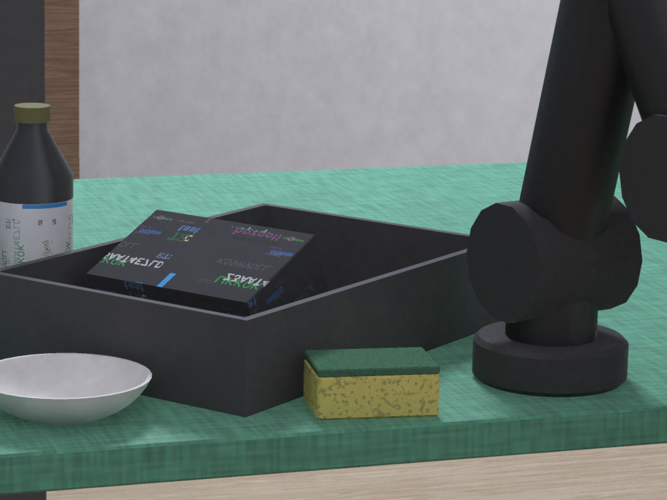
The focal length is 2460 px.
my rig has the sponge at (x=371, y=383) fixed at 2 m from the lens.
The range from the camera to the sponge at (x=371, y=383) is 2 m.
